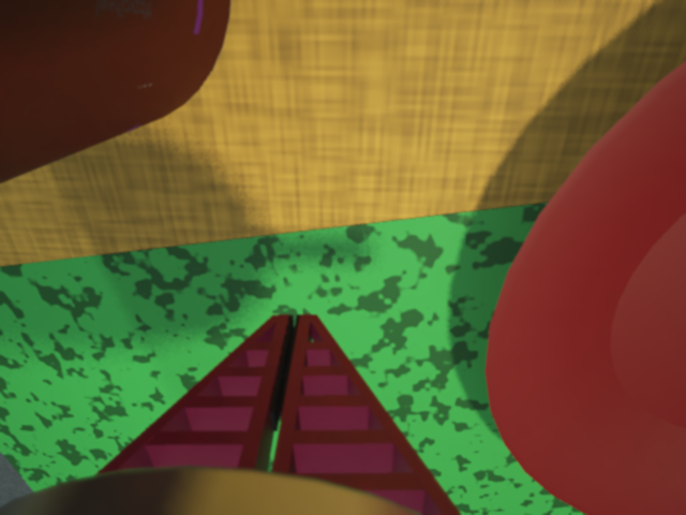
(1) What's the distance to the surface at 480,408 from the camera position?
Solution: 16.2 centimeters
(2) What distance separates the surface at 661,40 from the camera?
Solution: 10 centimeters
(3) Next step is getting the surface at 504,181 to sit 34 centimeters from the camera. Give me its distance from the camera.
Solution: 11.9 centimeters
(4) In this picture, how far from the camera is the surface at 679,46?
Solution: 10 centimeters
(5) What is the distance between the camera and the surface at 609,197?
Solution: 10.4 centimeters
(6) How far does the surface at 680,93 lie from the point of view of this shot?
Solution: 8.9 centimeters
